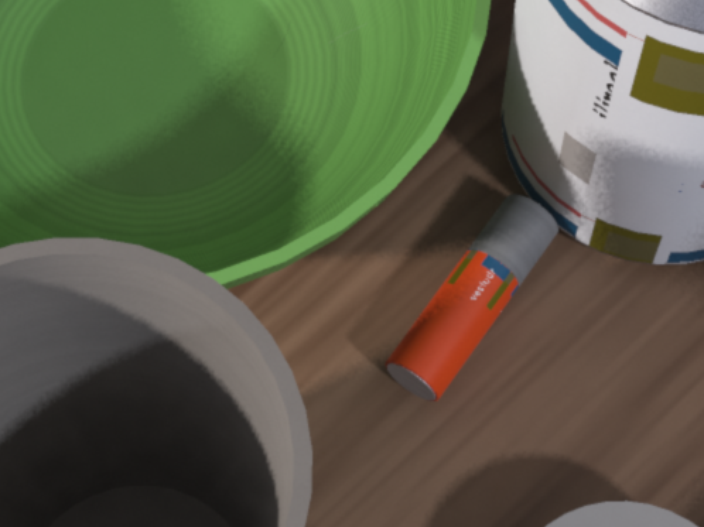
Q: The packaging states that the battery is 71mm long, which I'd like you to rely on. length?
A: You said it's 71mm.
